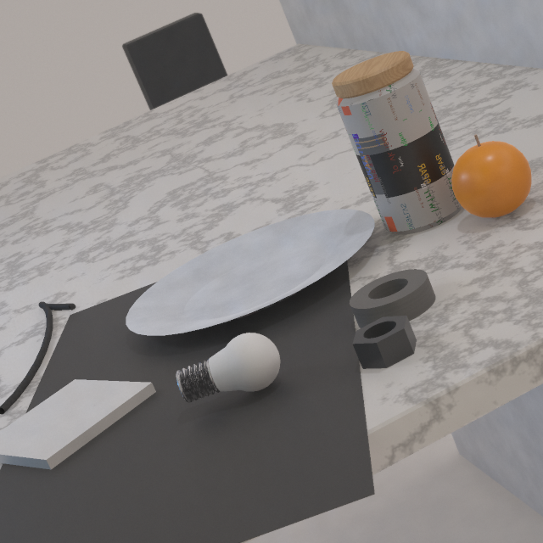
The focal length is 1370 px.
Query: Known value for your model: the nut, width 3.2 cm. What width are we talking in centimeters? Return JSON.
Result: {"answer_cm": 3.2}
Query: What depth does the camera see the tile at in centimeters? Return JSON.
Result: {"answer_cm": 79.9}
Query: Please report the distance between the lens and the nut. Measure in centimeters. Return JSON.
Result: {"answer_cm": 71}
